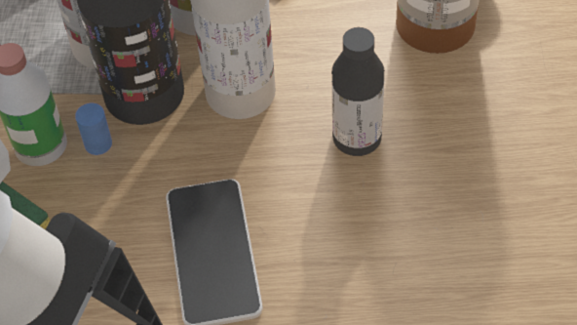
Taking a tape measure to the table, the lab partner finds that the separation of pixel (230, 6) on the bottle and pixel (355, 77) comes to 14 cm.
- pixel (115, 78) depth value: 116 cm
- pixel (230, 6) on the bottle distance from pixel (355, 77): 14 cm
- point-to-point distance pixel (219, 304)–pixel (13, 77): 30 cm
